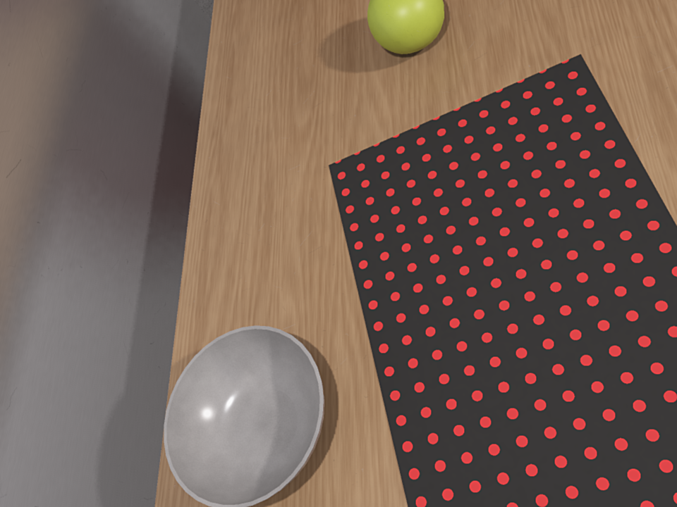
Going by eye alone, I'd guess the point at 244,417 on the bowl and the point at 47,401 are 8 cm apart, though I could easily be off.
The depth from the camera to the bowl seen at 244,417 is 59 cm.
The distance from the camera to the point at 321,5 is 80 cm.
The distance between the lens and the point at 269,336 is 58 cm.
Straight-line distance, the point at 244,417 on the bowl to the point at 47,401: 22 cm.
